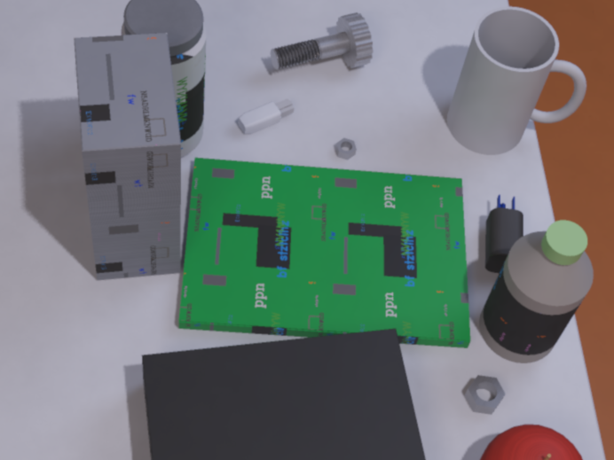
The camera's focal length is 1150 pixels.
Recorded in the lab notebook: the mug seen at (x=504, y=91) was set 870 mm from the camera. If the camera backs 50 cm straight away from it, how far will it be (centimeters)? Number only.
137
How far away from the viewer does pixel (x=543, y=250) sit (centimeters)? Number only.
75.4
